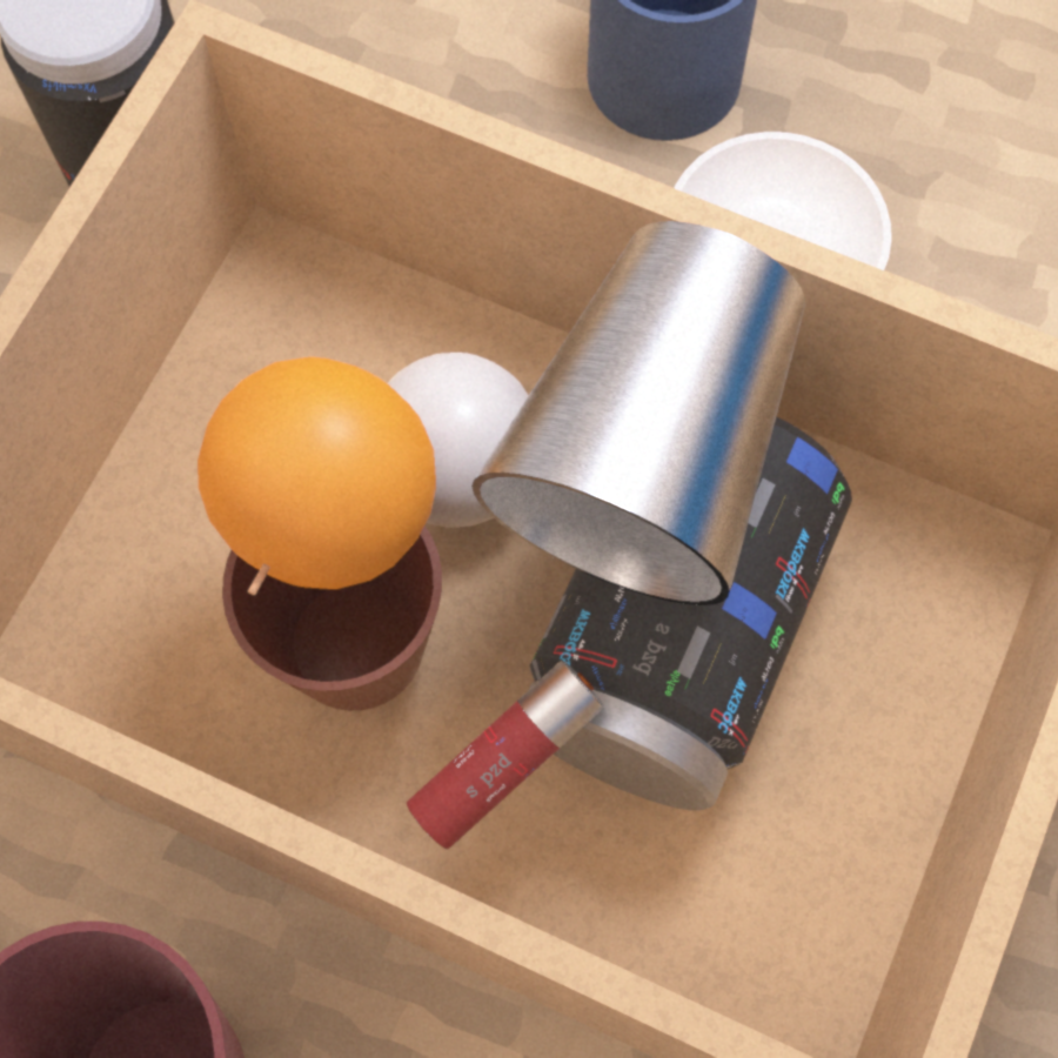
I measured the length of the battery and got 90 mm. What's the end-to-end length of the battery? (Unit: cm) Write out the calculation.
Real span = 9.0 cm, as given
There's nothing to calculate: the length is 9.0 cm.
